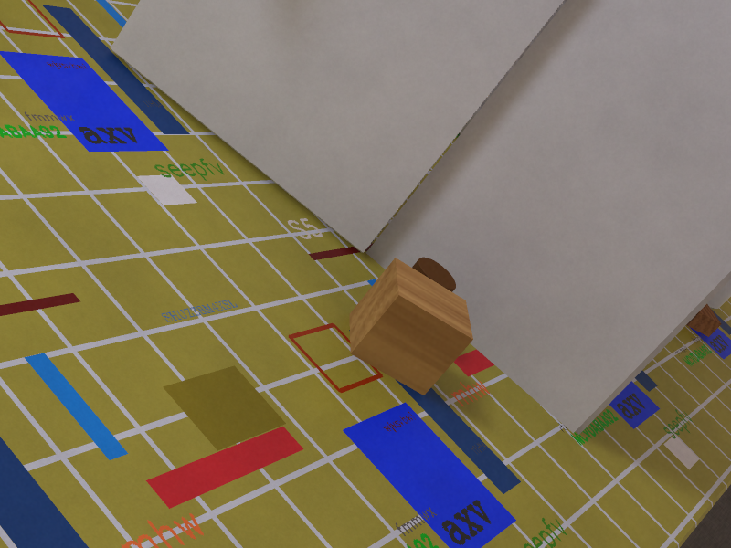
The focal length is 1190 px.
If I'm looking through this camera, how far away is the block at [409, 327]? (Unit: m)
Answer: 0.581
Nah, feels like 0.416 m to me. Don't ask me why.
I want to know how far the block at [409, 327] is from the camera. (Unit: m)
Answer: 0.581
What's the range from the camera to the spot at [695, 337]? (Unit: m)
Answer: 0.969
